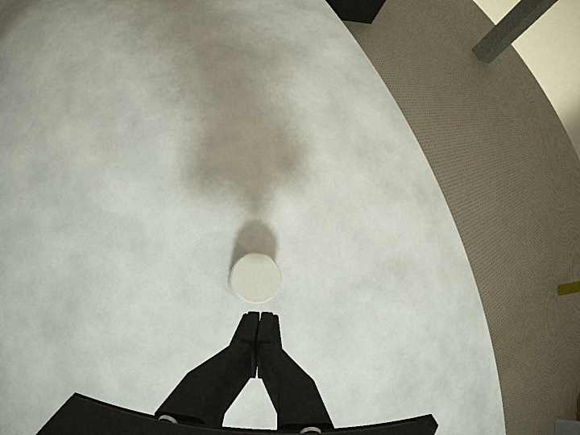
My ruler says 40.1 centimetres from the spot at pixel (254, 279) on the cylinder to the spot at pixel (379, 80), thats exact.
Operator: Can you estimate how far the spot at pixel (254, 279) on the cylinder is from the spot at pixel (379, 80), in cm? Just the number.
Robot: 40.1
